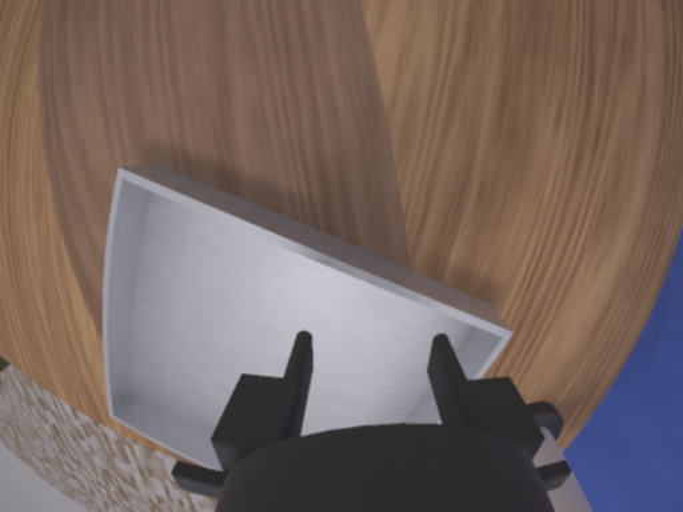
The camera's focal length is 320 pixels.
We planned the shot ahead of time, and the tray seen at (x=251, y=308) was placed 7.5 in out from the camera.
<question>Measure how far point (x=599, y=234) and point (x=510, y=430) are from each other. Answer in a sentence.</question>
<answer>The vector from point (x=599, y=234) to point (x=510, y=430) has a length of 7.3 in.</answer>
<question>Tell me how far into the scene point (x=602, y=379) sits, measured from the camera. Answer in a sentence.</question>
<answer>Point (x=602, y=379) sits 8.1 in from the camera.</answer>
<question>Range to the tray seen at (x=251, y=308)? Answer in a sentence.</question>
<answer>Measured from the camera, the tray seen at (x=251, y=308) is 7.5 in away.</answer>
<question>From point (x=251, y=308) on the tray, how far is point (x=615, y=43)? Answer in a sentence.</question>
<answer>From point (x=251, y=308) on the tray to point (x=615, y=43) it is 12.4 in.</answer>
